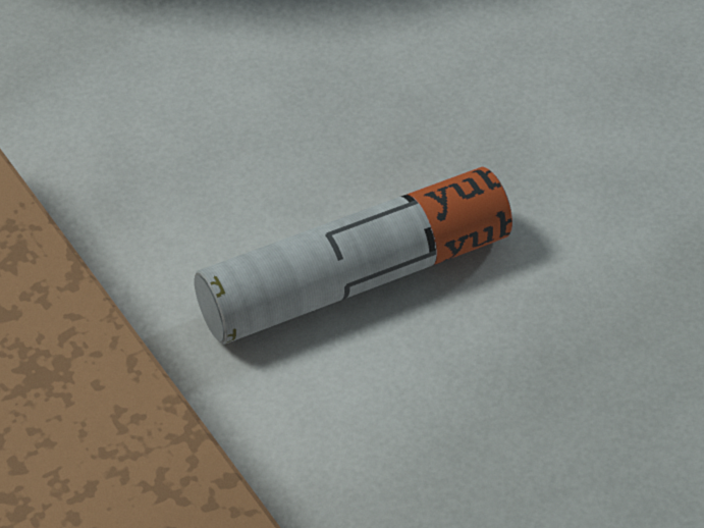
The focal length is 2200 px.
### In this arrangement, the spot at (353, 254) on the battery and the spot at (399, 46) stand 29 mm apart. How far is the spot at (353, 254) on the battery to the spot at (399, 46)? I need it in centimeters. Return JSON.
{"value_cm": 2.9}

